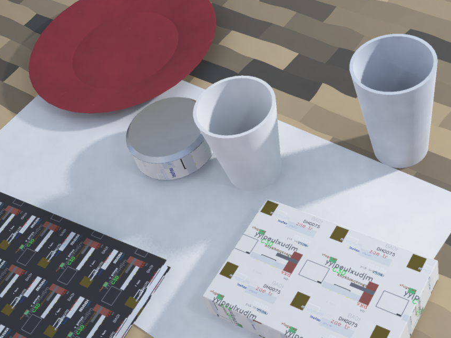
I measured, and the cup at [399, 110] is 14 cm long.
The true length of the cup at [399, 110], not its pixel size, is 14 cm.
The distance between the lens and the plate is 101.6 cm.
